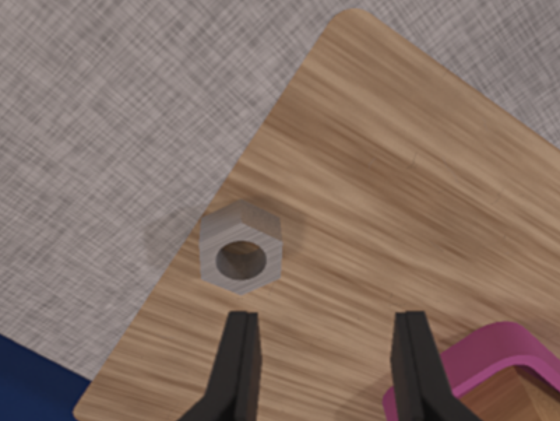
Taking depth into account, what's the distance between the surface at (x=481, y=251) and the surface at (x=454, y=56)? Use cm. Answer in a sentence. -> Between the surface at (x=481, y=251) and the surface at (x=454, y=56), the distance is 11.3 cm.
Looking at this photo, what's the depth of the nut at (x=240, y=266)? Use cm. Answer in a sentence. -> The z-distance from the camera to the nut at (x=240, y=266) is 27.6 cm.
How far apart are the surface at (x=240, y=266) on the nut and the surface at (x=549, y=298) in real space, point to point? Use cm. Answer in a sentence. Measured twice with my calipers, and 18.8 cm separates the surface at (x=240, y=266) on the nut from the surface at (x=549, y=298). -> A string stretched from the surface at (x=240, y=266) on the nut to the surface at (x=549, y=298) would measure 18.8 cm.
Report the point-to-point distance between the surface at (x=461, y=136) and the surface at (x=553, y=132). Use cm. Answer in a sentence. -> Going straight from the surface at (x=461, y=136) to the surface at (x=553, y=132) covers 4.6 cm.
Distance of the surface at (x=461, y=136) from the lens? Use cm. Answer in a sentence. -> The distance between the lens and the surface at (x=461, y=136) is 25.3 cm.
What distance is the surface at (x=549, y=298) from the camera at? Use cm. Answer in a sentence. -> The depth at the surface at (x=549, y=298) is 31.8 cm.
